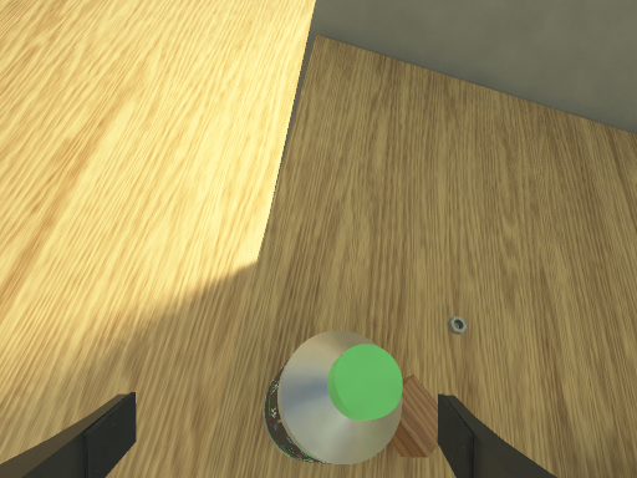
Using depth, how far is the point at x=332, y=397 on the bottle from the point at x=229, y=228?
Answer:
Estimated: 98.7 cm.
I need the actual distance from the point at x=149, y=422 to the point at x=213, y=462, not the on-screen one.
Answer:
Approximately 72.1 cm.
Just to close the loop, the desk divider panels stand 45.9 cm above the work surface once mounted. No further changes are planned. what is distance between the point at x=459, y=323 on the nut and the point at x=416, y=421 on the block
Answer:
~11.1 cm
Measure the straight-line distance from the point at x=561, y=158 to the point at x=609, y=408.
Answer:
Just about 27.8 cm.
